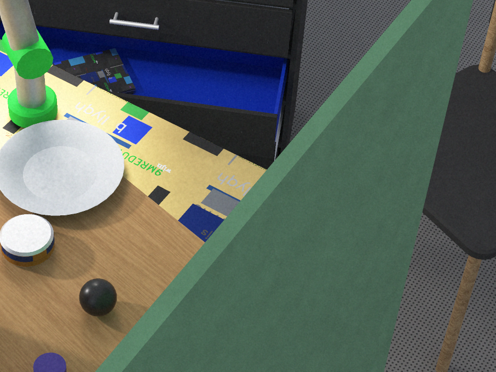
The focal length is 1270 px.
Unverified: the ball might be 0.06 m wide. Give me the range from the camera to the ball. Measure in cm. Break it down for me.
Real size ≈ 5.5 cm
Edge pixels: (81, 305), (114, 289)
Size in the image = √((114 - 81)² + (305 - 289)²) = 37 px
Depth = focal length × real size / size in the image = 1270 × 5.5 / 37 = 188.8 cm
